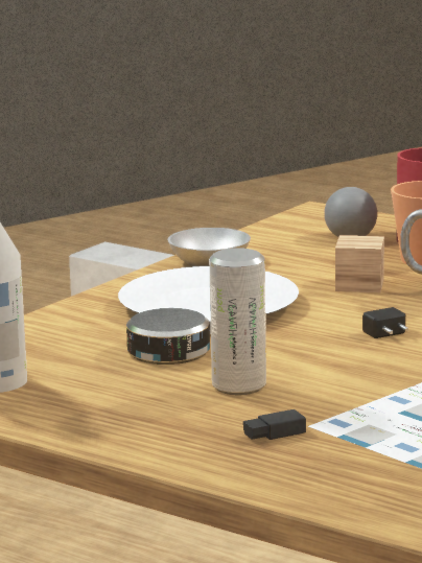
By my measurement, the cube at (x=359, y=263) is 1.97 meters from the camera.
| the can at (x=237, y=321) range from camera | 1.65 meters |
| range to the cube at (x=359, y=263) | 1.97 meters |
